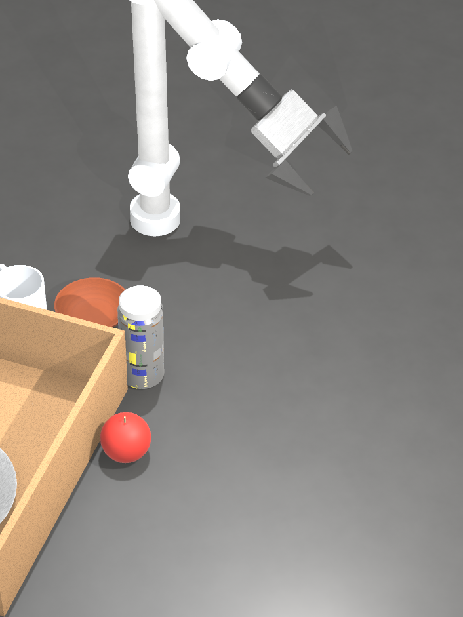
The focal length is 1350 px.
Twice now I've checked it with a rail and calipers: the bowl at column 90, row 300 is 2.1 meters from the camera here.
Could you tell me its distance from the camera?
According to the information above, 2.1 meters.
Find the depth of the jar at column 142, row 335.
That's 1.9 meters.
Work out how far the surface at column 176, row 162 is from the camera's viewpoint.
It's 2.2 meters away.
